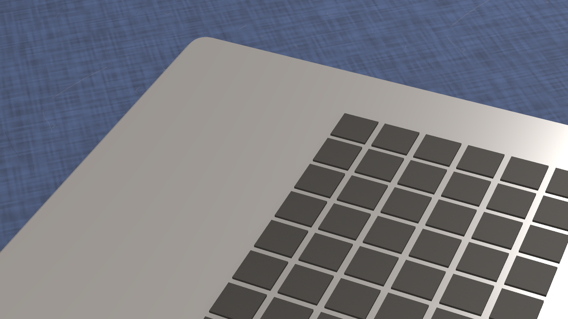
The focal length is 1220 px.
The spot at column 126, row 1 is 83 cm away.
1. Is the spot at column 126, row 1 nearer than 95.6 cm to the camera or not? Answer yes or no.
Yes.
